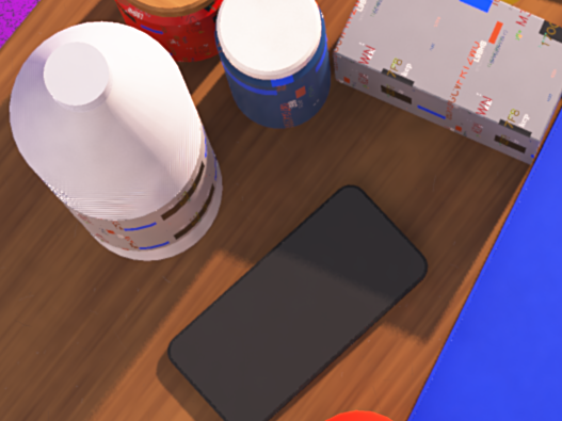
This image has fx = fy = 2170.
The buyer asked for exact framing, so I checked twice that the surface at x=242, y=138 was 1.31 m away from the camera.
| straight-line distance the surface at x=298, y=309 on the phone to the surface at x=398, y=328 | 0.06 m |
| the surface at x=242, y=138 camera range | 1.31 m |
